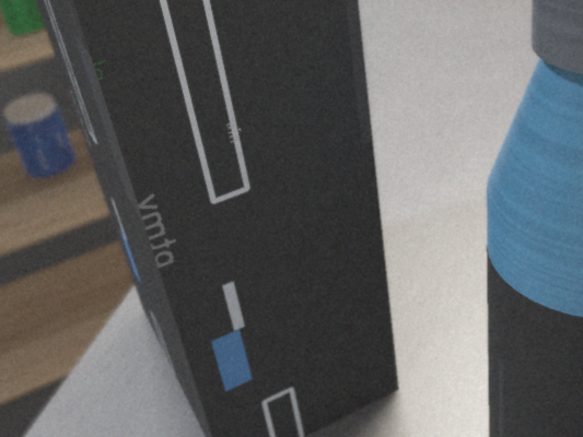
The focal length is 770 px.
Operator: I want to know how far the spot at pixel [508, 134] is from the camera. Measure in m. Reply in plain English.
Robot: Roughly 0.153 metres from the viewpoint.
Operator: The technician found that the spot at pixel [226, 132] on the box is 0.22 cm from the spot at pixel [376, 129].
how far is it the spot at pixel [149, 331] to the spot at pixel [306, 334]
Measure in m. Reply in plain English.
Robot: Close to 0.094 metres.
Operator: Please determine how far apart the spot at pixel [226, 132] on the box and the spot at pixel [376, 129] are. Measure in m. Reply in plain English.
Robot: About 0.224 metres, going by the photo. Is 0.22 cm a typo?
